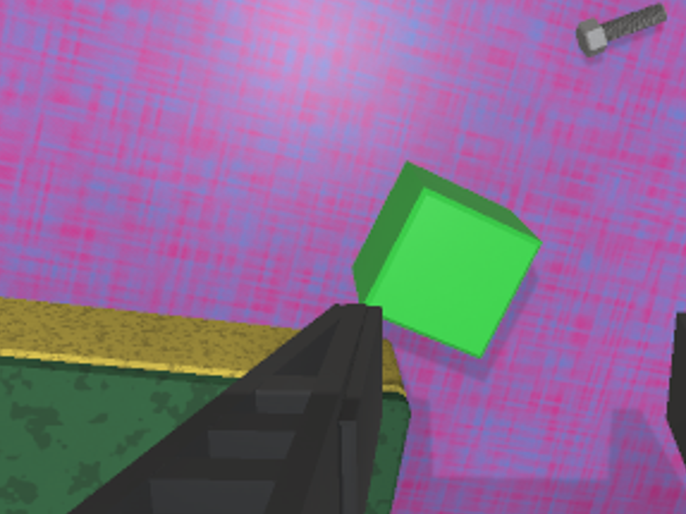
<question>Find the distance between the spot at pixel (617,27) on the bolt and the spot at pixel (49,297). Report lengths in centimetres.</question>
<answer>14.8 centimetres.</answer>
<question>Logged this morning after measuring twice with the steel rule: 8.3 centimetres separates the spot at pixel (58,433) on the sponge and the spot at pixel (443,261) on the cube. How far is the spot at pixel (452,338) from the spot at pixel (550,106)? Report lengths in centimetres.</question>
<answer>6.4 centimetres.</answer>
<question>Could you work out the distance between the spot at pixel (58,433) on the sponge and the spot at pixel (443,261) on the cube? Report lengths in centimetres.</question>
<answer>8.3 centimetres.</answer>
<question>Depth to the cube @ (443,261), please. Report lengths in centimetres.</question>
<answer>17.6 centimetres.</answer>
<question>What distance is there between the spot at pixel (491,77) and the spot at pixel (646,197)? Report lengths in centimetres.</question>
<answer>5.4 centimetres.</answer>
